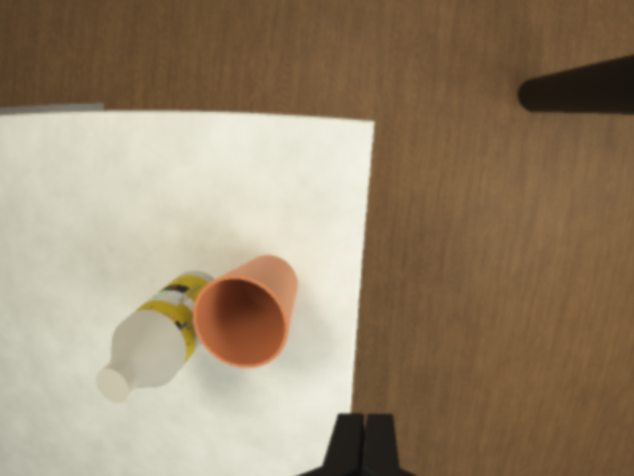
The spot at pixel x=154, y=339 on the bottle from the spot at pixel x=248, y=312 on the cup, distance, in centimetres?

Roughly 12.7cm.

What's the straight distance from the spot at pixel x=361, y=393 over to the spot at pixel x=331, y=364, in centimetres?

Roughly 99.8cm.

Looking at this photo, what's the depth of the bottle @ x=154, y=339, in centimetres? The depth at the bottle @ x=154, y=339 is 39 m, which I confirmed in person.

39 m can't be right. It looks like about 39.4cm.

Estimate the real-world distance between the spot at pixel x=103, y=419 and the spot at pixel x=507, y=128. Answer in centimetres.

Roughly 111.2cm.

